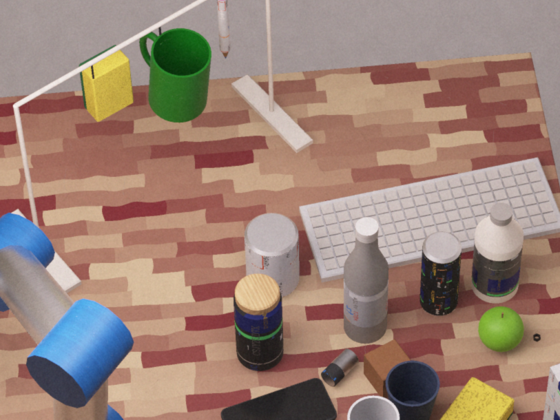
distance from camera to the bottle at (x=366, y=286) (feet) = 10.2
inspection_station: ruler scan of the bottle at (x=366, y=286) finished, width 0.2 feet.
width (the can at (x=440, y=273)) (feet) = 0.2
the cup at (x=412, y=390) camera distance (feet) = 10.6
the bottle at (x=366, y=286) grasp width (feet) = 0.2
